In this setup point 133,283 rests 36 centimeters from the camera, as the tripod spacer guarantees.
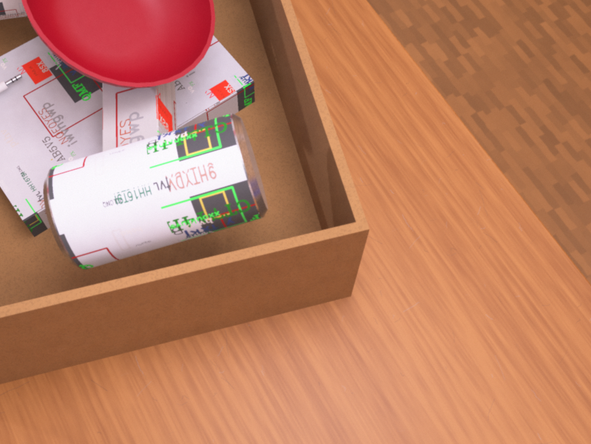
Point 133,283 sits 36 centimeters from the camera.
